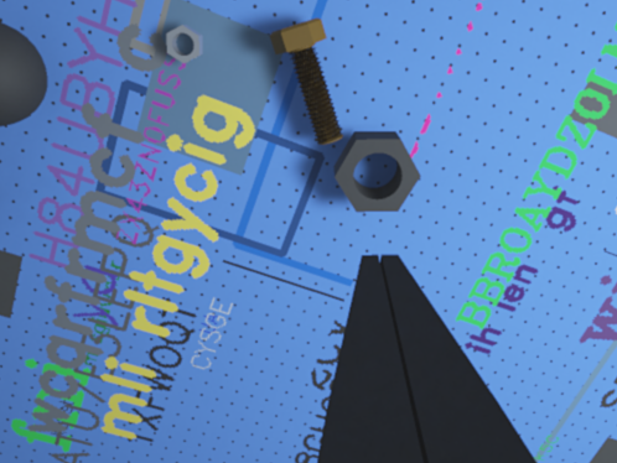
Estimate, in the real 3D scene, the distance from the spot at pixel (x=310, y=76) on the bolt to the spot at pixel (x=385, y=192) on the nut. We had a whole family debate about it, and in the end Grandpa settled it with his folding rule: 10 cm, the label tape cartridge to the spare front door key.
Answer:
My estimate is 6 cm.
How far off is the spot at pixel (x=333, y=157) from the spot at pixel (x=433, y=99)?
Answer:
The distance is about 5 cm.
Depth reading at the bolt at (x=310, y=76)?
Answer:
21 cm or so.
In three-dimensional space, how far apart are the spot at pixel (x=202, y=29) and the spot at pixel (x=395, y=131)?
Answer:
Looks like 9 cm.
